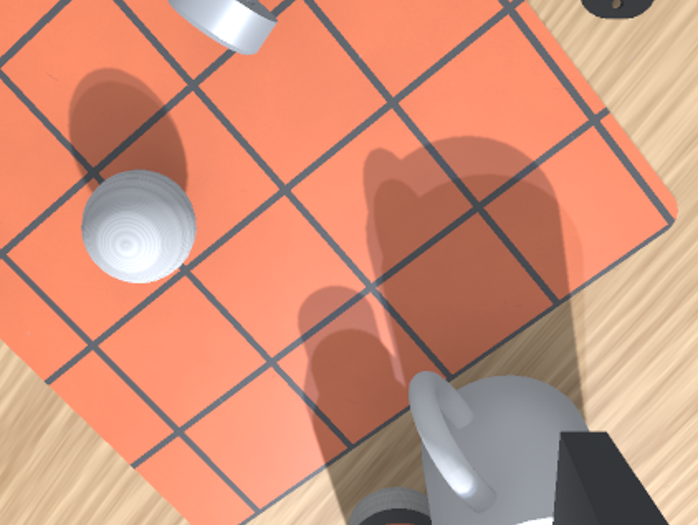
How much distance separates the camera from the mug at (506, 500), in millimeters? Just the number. 299
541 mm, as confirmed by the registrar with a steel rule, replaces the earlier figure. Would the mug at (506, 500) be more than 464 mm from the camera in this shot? Yes
